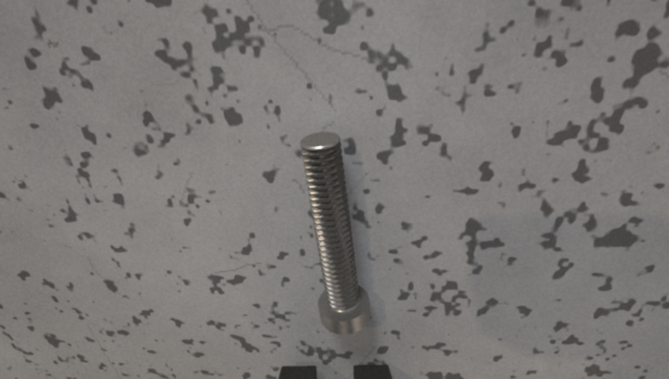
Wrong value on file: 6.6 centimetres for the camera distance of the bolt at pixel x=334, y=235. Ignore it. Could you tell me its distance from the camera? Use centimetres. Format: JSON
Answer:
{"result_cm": 8.1}
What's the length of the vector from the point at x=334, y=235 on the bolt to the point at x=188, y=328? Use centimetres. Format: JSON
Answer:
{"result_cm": 6.3}
